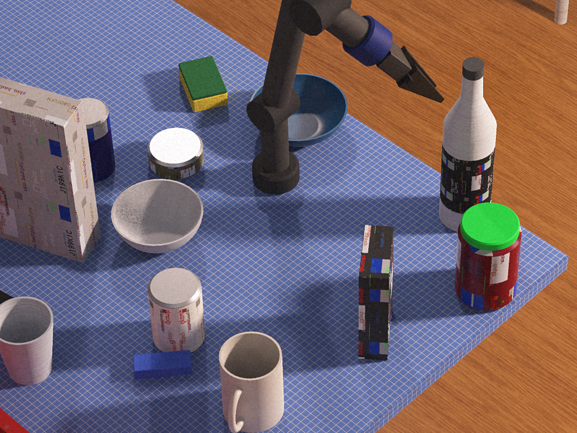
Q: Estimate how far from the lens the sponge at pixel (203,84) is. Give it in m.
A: Depth: 3.17 m.
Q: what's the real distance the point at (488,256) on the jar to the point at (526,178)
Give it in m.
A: Looks like 1.4 m.
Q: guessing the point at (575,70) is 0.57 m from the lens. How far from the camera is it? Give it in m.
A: I'd estimate 4.38 m.
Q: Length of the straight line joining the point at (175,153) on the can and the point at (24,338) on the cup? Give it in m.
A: Looks like 0.41 m.
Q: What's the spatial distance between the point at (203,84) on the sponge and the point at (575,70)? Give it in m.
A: Close to 1.43 m.
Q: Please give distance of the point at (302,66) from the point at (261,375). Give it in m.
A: Roughly 1.73 m.
